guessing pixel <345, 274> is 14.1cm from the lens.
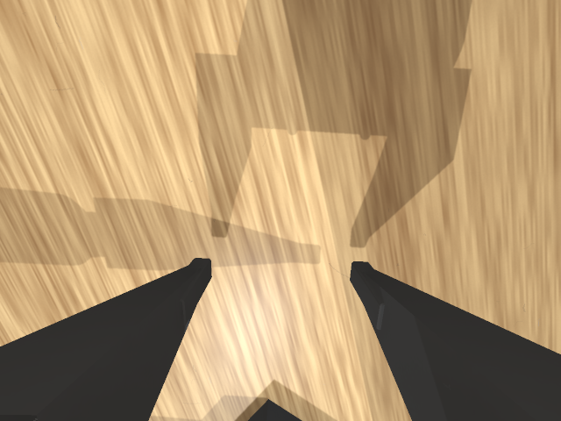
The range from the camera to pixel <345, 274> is 12.5cm.
